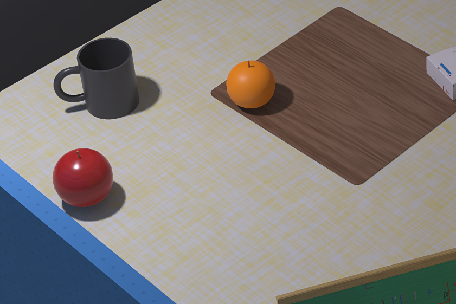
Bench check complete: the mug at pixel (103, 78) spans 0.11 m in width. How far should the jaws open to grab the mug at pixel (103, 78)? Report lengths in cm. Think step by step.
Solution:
Real size ≈ 11.0 cm (as stated)
Answer: 11.0 cm
